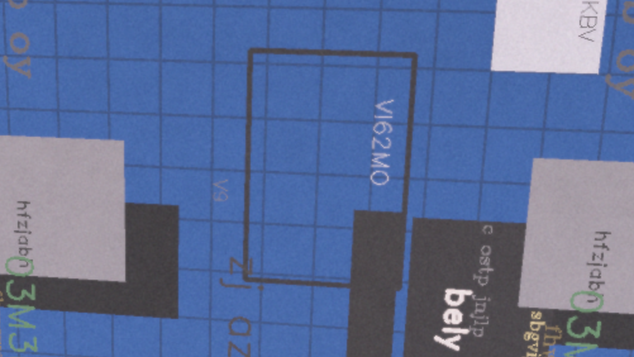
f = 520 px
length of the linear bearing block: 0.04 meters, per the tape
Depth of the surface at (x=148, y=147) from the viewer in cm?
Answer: 14.8
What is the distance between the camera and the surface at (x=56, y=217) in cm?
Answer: 15.2
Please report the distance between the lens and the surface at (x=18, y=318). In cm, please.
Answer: 15.8
